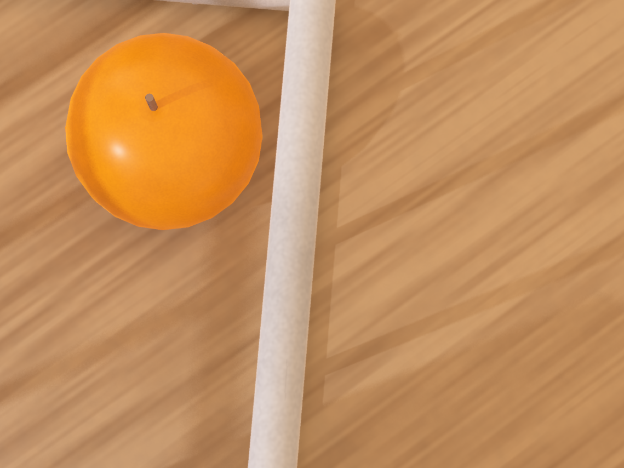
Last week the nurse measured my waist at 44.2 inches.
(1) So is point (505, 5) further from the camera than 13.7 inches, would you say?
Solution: Yes.
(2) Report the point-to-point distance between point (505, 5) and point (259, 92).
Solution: 3.8 inches.
